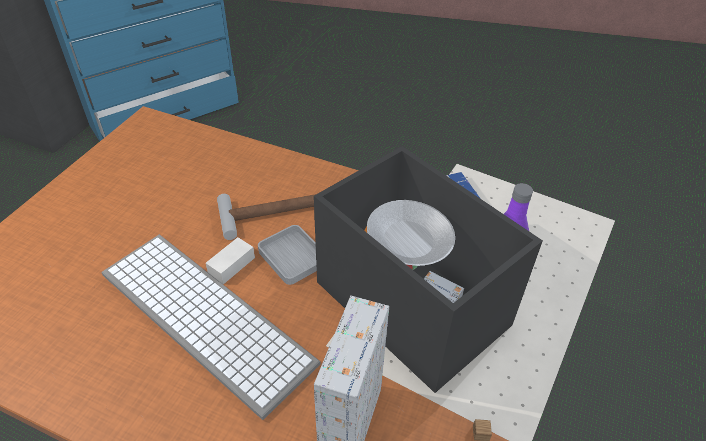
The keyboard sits 1014 mm from the camera.
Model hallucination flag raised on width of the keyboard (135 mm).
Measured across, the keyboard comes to 129 mm.
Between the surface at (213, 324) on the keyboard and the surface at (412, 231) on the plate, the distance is 376 mm.
